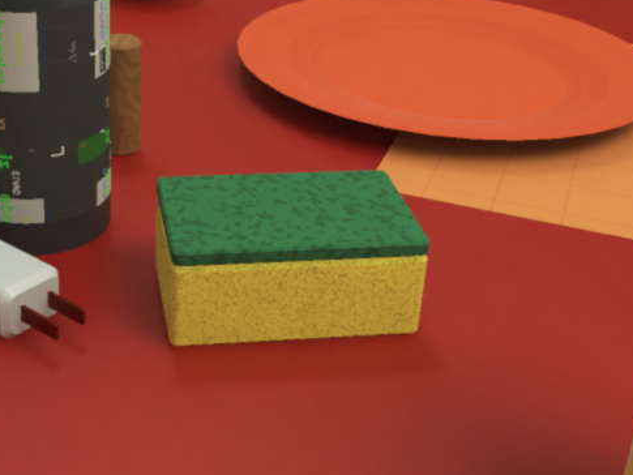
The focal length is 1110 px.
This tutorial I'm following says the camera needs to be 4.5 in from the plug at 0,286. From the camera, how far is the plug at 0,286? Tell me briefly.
15.1 in or so.
